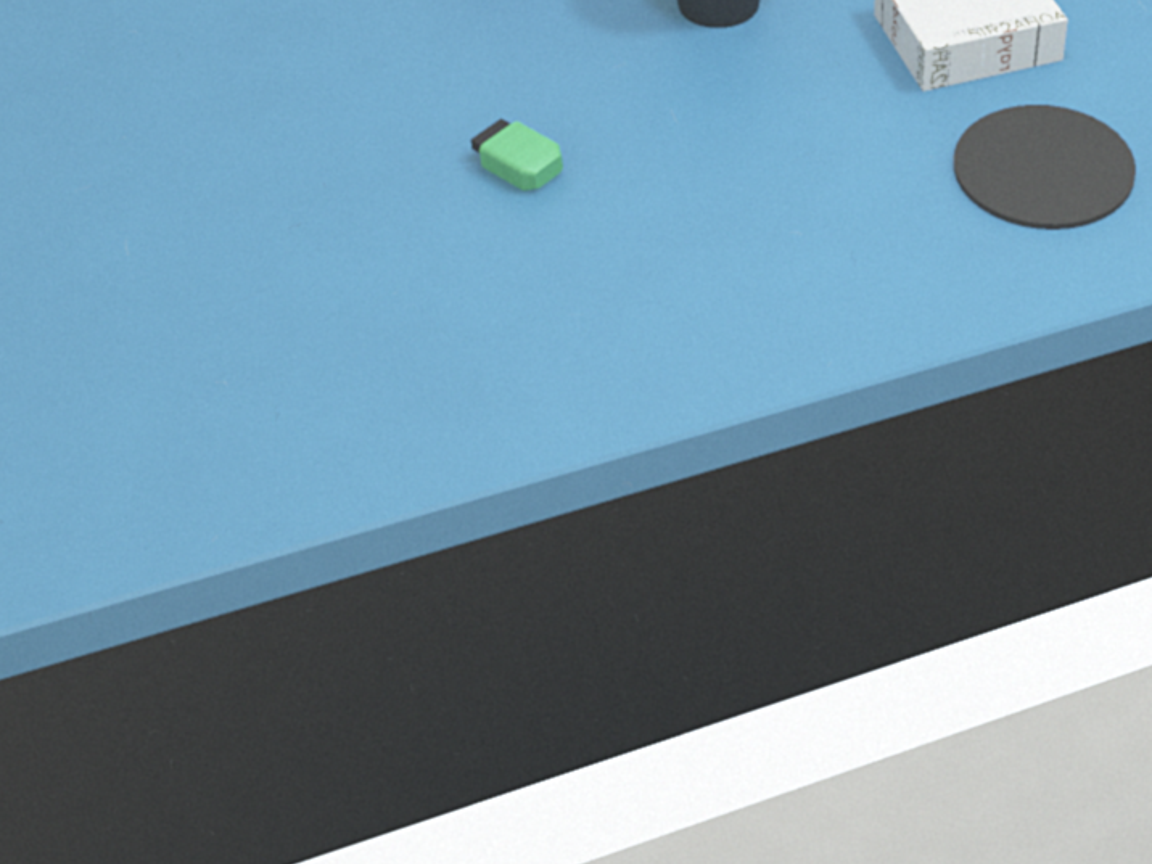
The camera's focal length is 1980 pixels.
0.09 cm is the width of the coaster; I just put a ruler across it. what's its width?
About 0.09 metres, going by the photo. Is 0.09 cm a typo?
